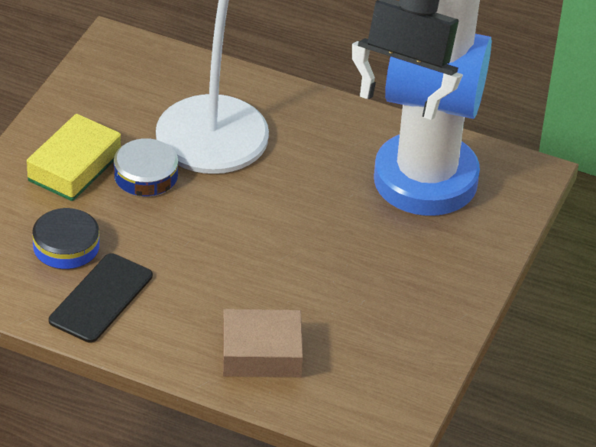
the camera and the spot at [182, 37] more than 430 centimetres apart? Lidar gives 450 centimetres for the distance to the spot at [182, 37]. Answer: yes
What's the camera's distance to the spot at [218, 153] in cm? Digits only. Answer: 321
